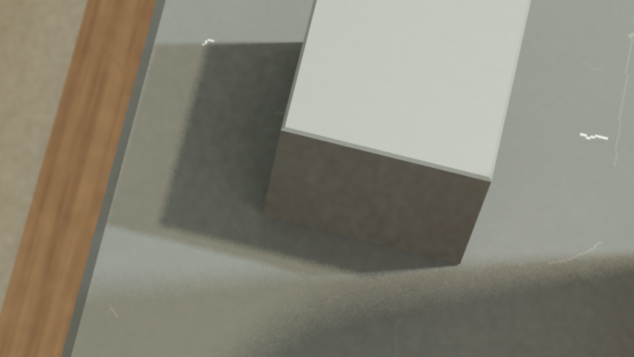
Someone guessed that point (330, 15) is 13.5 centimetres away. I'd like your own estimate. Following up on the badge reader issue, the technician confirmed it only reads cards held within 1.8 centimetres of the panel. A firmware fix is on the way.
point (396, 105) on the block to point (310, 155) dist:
1.9 centimetres
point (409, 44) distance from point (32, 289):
71.5 centimetres
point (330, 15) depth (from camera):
58.5 centimetres
